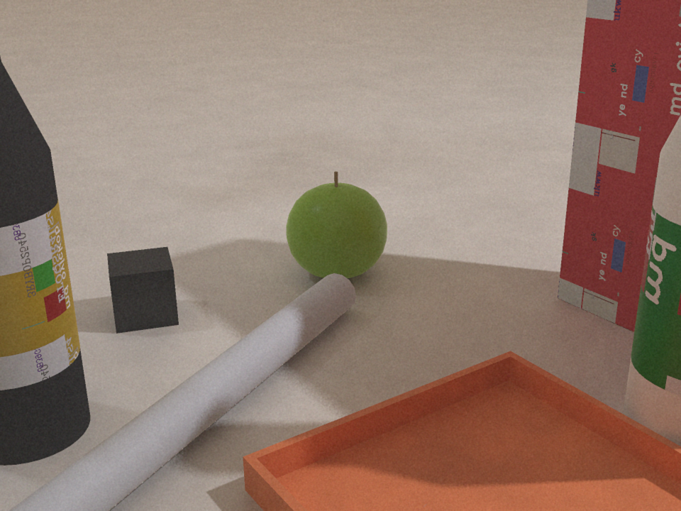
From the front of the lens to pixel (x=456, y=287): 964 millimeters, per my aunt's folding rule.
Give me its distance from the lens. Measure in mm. 964
